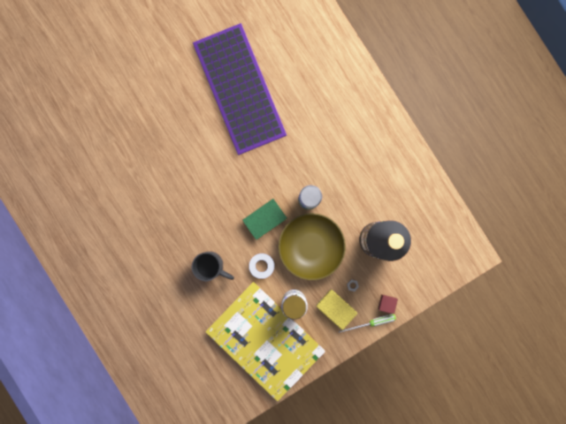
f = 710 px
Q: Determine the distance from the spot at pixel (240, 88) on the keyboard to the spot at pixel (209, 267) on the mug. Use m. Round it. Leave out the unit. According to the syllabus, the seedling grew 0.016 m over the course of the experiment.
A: 0.4
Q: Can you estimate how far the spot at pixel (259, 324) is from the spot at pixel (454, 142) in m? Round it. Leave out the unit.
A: 1.3
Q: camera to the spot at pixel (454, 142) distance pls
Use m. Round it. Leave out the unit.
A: 2.7
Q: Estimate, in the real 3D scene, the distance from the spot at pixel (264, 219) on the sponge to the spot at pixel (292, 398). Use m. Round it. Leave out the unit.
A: 1.2
